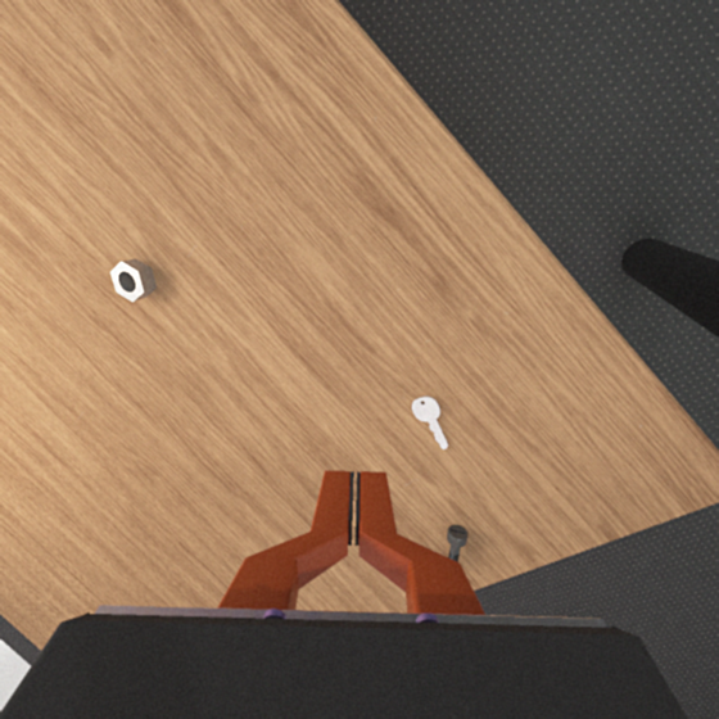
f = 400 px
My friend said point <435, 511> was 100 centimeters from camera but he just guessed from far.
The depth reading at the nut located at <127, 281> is 37.9 centimeters.
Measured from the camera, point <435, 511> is 38.4 centimeters away.
